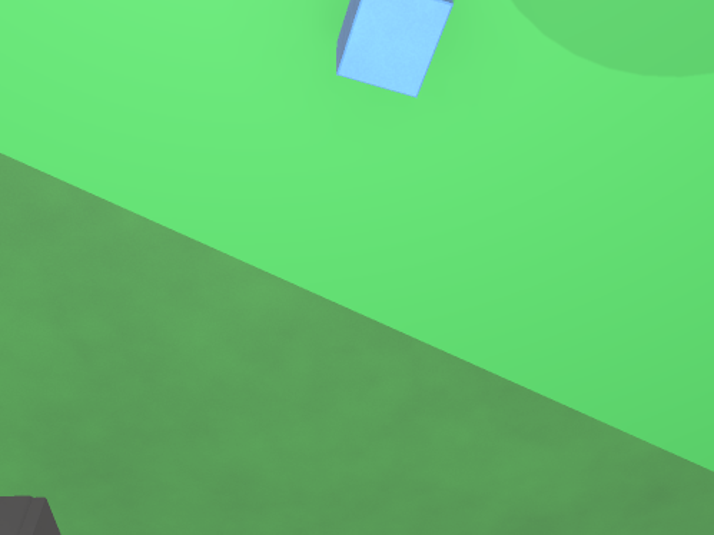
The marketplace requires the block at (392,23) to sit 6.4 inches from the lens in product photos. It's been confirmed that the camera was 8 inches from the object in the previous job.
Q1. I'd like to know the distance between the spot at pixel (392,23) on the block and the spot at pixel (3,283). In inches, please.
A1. ~7.7 inches

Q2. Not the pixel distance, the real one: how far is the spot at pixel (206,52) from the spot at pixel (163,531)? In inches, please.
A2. About 10.8 inches apart.

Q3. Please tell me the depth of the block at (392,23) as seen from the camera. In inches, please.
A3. It's about 10.6 inches away.

